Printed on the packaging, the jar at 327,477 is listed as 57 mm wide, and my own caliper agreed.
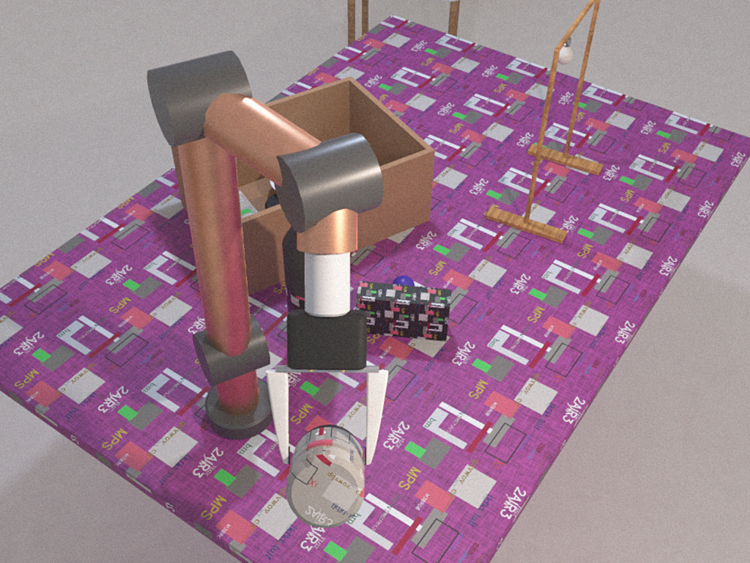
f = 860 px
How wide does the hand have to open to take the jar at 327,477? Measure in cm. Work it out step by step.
Actual size = 5.7 cm (given)
So the width is 5.7 cm.
